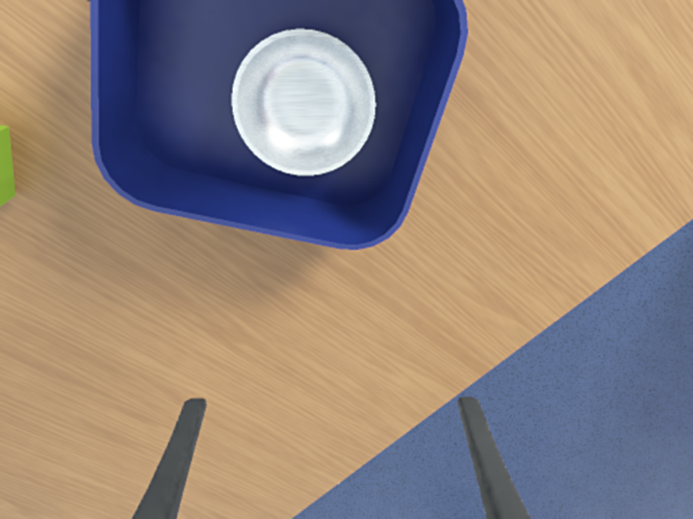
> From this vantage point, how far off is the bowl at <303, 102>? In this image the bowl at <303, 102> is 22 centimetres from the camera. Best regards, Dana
22 centimetres.
